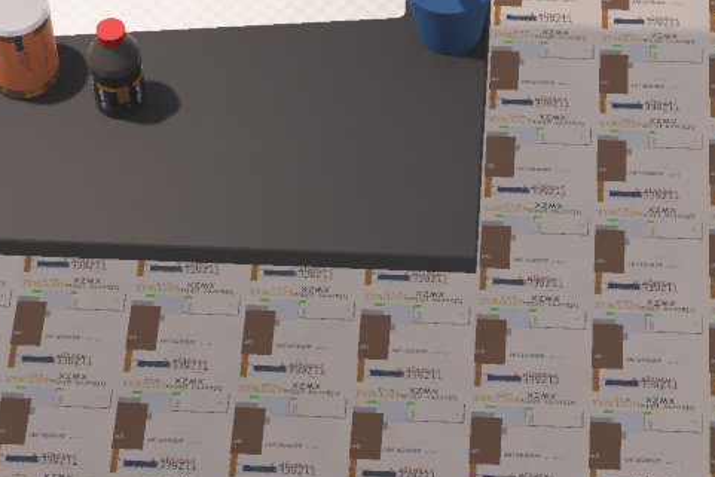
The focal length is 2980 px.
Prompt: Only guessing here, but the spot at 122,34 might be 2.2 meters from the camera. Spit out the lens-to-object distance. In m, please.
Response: 3 meters.

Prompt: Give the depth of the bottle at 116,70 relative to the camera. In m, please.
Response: 3.1 meters.

